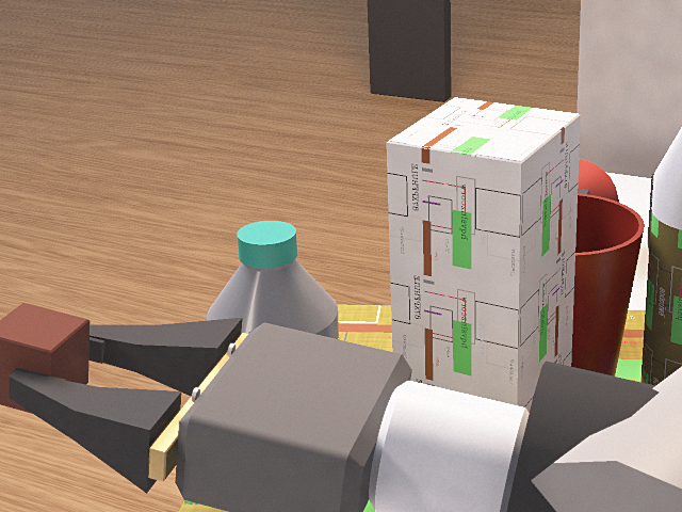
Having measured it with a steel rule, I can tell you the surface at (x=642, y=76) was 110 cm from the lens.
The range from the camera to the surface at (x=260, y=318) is 63.3 cm.
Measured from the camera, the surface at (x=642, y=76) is 110 cm away.
